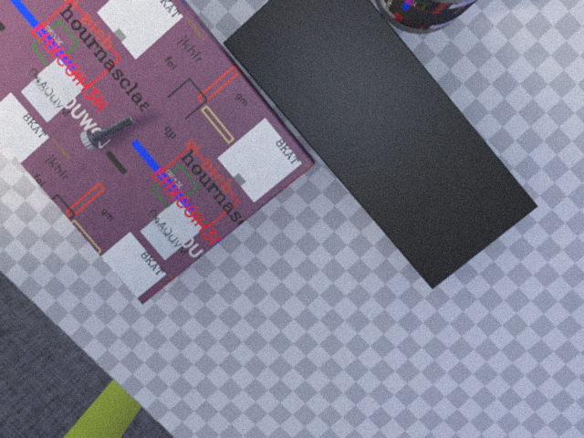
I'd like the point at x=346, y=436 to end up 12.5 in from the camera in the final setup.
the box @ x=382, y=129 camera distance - 12.7 in
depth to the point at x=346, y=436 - 15 in
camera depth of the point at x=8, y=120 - 12.4 in
